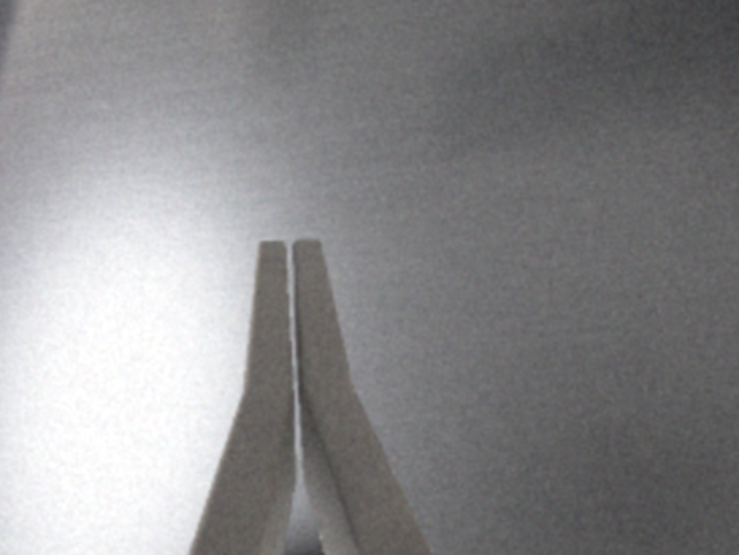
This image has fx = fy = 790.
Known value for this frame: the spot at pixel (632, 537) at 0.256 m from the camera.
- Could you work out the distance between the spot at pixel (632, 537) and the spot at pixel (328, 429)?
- around 0.194 m
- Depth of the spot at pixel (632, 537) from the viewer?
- 0.256 m
